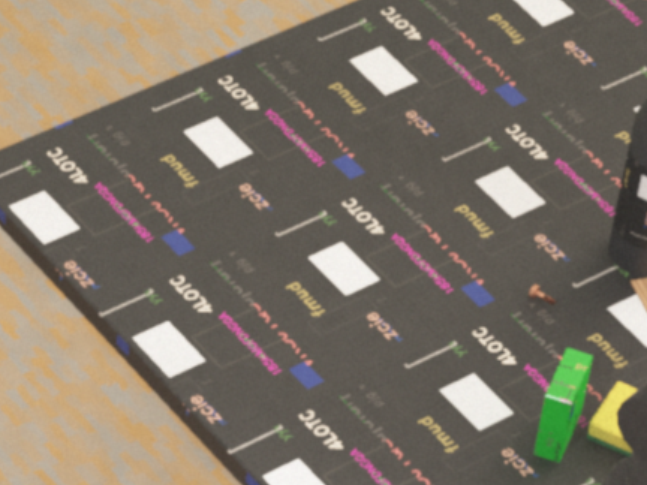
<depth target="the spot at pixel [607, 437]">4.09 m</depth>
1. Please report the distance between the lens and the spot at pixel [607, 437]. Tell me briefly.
4.09 m.
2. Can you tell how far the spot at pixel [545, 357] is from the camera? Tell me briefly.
Depth: 4.18 m.
